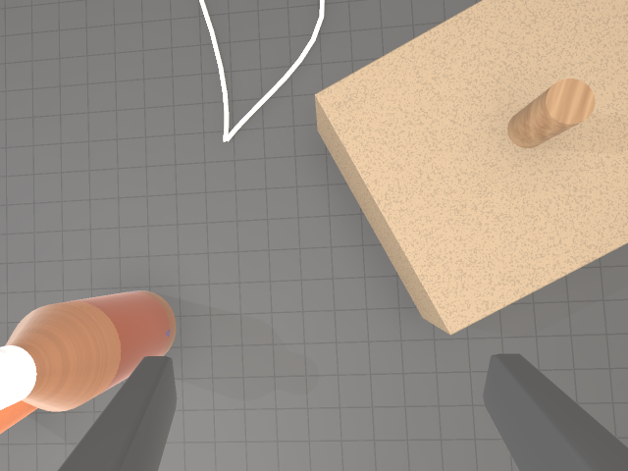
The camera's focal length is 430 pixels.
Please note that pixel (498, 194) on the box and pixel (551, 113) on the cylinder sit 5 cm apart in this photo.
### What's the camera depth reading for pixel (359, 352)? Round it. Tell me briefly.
The camera is separated from pixel (359, 352) by 30 cm.

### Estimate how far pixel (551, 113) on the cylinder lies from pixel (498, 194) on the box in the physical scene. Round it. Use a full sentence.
In the real scene, pixel (498, 194) on the box and pixel (551, 113) on the cylinder are separated by 5 cm, point to point.

